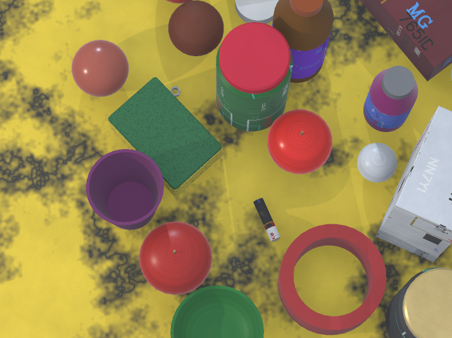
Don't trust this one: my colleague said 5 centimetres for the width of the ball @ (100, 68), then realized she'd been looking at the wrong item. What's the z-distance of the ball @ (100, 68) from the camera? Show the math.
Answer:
Real size ≈ 5.6 cm
Edges: (71, 68), (128, 68)
Size in the image = 128 - 71 = 57 px
Focal length ≈ 1380 px
Distance = focal length · real size / size in the image = 1380 · 5.6 / 57 = 135.6 cm
